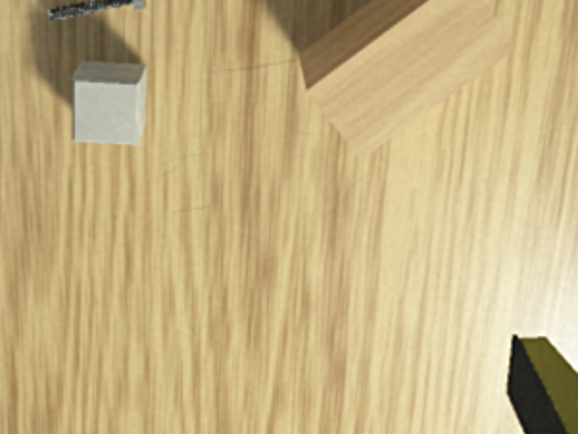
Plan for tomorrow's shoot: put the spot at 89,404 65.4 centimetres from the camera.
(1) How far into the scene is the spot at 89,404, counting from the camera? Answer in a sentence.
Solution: The spot at 89,404 has a depth from the camera of 48.7 centimetres.
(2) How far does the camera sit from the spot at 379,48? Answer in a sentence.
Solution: The camera sees the spot at 379,48 at a depth of 35.8 centimetres.
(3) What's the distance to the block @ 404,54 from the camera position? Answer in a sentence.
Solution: The z-distance from the camera to the block @ 404,54 is 35.9 centimetres.
